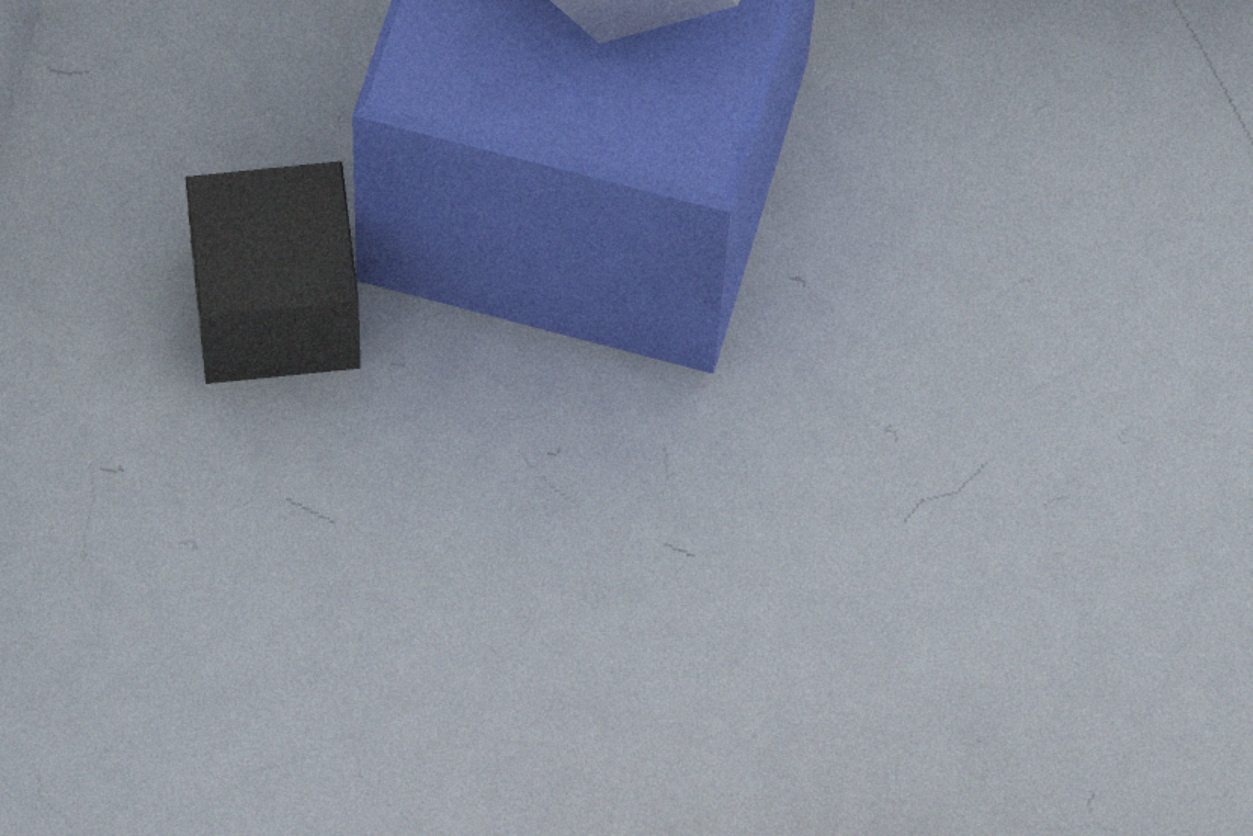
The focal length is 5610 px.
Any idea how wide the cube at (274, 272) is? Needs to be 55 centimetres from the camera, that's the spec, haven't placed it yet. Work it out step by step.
Depth: about 72.0 cm
Edge pixels: (196, 280), (352, 264)
Span in the image = sqrt((352 - 196)^2 + (280 - 264)^2) = 157 px
Real span = depth * span in the image / focal length = 72.0 * 157 / 5610 = 2.0 cm
